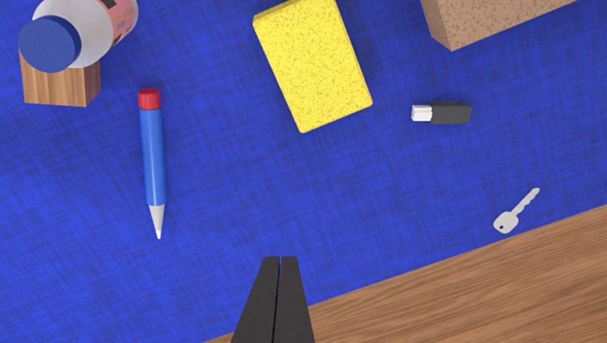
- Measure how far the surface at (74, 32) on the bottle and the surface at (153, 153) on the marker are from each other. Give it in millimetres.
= 166
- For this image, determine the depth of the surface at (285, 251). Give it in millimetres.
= 537
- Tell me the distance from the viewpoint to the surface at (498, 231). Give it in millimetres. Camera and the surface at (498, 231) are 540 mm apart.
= 540
